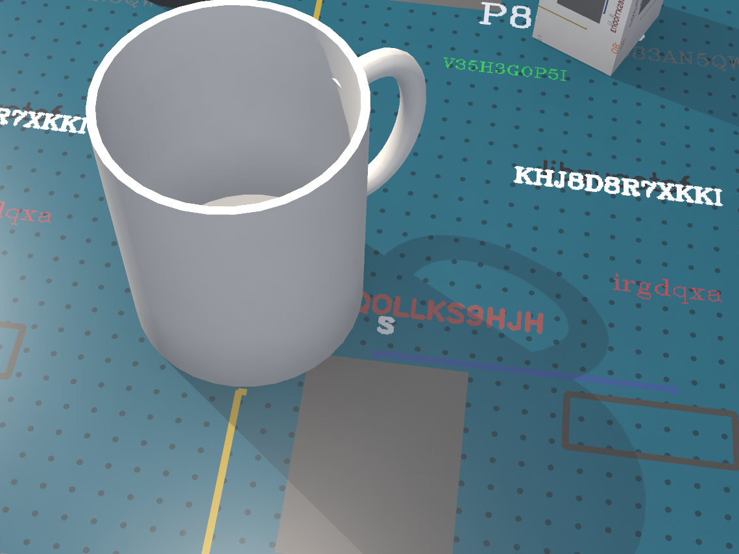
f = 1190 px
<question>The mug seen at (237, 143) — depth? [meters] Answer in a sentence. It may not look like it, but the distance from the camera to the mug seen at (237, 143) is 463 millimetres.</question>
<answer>The camera sees the mug seen at (237, 143) at a depth of 0.463 meters.</answer>
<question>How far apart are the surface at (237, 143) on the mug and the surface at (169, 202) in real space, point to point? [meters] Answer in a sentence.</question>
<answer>A string stretched from the surface at (237, 143) on the mug to the surface at (169, 202) would measure 0.111 meters.</answer>
